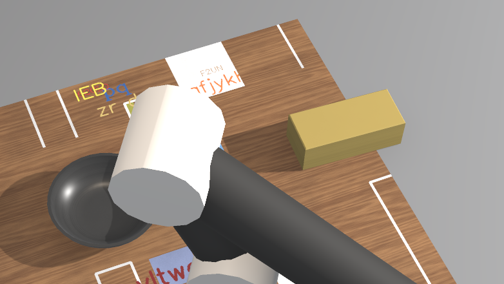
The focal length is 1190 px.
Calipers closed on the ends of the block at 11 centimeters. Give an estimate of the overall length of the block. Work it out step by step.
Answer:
Real size = 11.0 cm (as stated)
Answer: 11.0 cm
